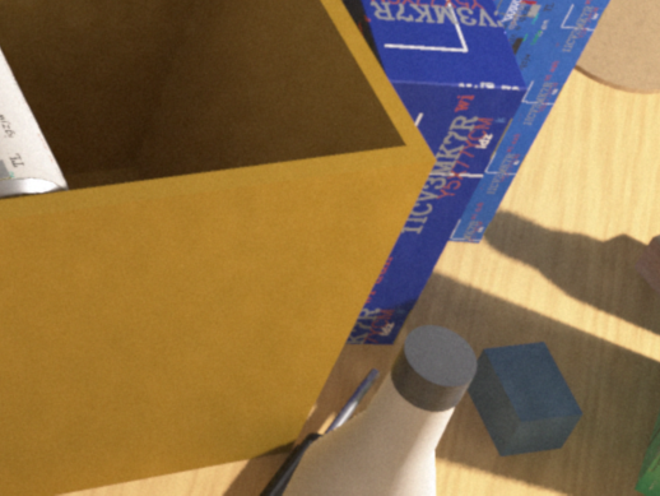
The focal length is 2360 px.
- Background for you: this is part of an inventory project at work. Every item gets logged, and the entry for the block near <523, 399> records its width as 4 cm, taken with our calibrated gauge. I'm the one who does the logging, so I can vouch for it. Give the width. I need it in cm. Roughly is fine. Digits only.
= 4
